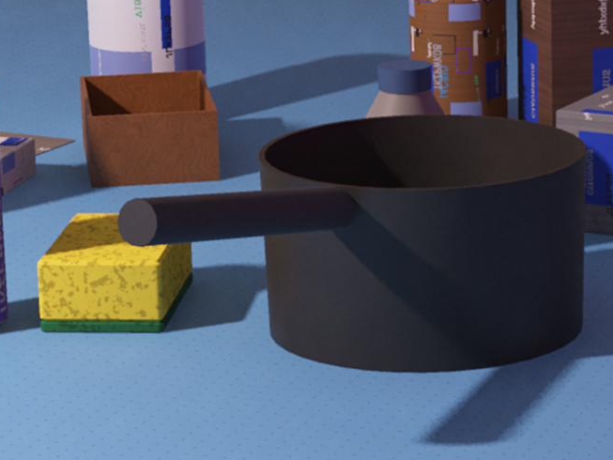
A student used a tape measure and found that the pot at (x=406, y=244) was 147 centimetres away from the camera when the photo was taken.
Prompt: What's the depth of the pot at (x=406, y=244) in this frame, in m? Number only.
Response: 1.47

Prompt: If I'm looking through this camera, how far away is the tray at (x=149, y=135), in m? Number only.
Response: 1.88

